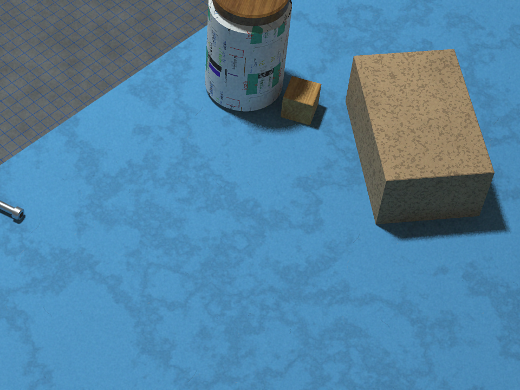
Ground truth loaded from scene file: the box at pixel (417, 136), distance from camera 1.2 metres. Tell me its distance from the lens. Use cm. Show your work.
Depth ≈ 120.0 cm (as stated)
Answer: 120.0 cm
